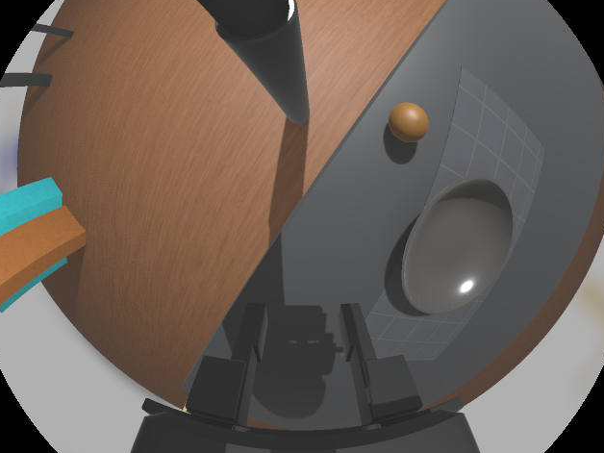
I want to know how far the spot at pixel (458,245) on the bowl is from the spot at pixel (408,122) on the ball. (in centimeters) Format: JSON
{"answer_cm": 17.7}
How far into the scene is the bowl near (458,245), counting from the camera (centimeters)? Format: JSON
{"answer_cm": 21.9}
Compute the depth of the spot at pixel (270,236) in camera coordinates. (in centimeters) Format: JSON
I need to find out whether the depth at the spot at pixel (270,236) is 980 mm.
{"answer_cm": 92}
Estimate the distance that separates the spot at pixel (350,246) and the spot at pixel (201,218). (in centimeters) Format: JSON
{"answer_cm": 86.6}
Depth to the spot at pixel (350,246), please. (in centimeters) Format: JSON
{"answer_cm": 23.2}
